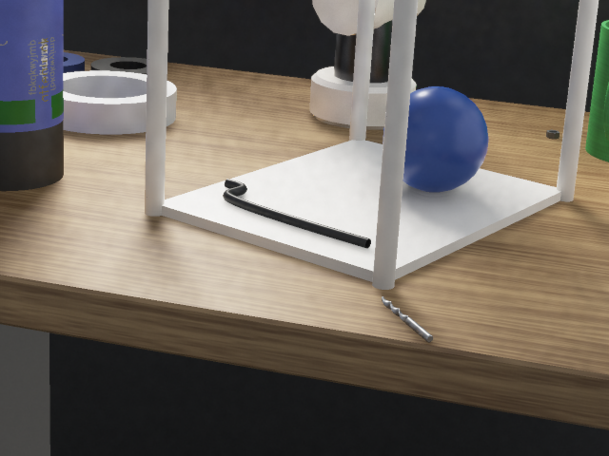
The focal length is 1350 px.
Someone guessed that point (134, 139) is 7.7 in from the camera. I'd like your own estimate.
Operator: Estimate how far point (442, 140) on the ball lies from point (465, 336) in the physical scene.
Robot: The straight-line distance between point (442, 140) on the ball and point (465, 336) is 8 in.
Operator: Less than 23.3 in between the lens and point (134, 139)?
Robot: no
